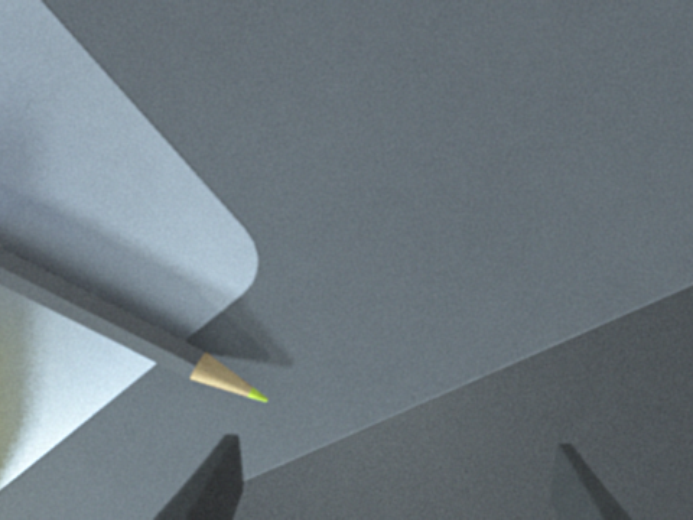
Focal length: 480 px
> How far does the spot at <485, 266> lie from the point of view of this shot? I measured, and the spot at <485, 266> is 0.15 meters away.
0.15 meters
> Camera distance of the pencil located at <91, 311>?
0.157 meters
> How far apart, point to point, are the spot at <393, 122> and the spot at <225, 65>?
0.051 meters
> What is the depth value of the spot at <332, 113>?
0.142 meters
